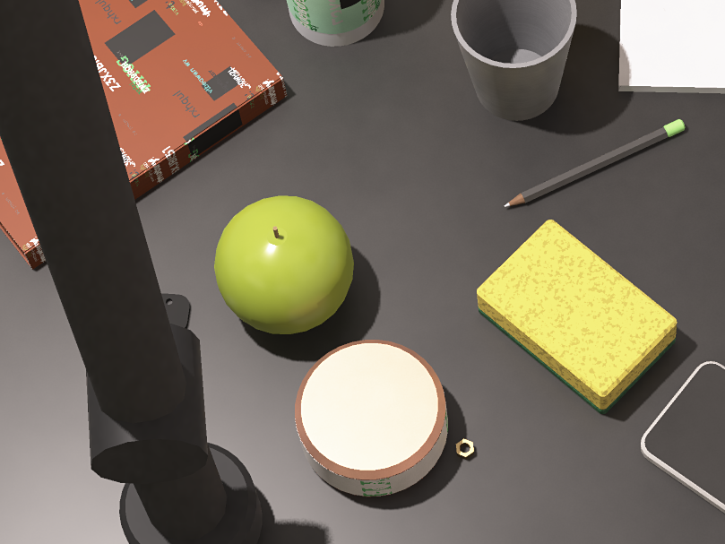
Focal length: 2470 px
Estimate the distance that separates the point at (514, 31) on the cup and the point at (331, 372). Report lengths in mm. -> 253
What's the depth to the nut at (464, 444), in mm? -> 1404
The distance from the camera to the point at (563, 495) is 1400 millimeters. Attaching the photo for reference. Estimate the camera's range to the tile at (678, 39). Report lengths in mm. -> 1515
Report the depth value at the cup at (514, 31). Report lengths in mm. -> 1511
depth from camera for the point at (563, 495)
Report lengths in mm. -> 1400
